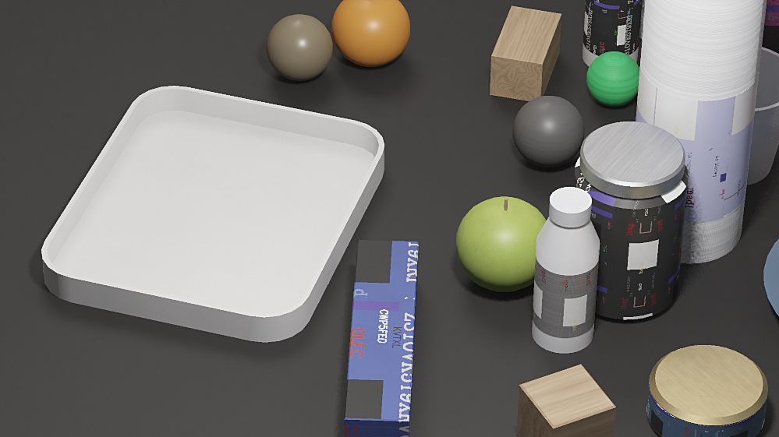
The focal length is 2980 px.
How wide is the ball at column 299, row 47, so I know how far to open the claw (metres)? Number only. 0.05
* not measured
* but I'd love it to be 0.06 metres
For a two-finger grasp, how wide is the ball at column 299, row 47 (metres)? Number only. 0.05
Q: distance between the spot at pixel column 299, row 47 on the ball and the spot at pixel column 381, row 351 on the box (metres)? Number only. 0.37
